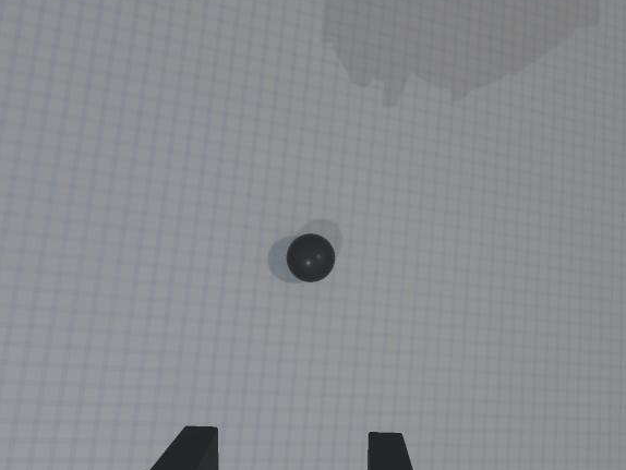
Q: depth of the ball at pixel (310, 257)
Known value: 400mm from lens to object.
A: 400mm
